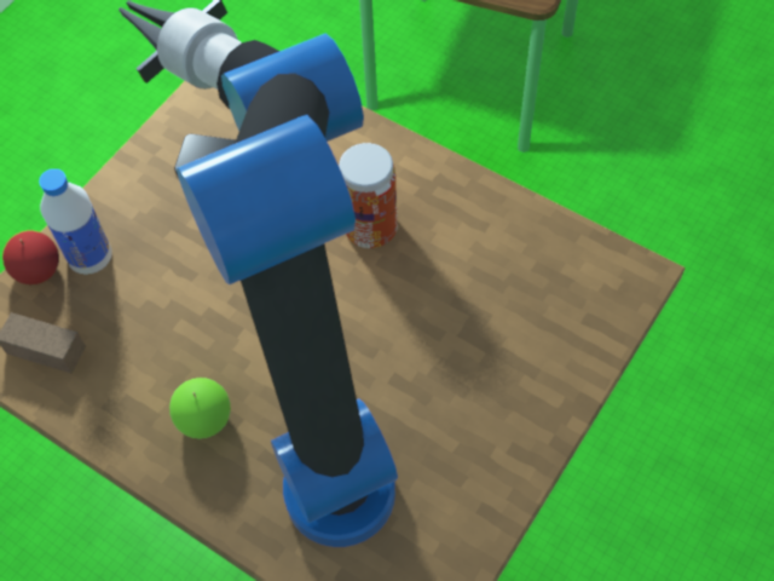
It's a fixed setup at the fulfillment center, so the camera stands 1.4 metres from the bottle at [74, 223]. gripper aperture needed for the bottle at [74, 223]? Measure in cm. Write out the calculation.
Depth ~ 140.0 cm (your figure)
Edges: (50, 232), (94, 210)
Size in pixels = sqrt((94 - 50)**2 + (232 - 210)**2) = 49 px
Focal length ~ 1110 px
Real size = depth * size in pixels / focal length = 140.0 * 49 / 1110 = 6.2 cm
